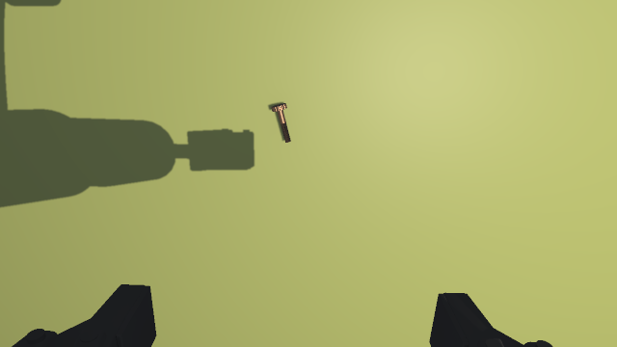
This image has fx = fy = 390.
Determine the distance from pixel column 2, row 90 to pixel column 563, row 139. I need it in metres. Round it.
0.54
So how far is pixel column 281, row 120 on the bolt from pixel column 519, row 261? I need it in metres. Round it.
0.3
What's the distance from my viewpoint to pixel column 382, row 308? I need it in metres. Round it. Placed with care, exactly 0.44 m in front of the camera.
0.44
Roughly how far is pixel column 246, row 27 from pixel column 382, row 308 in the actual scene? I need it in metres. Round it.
0.33
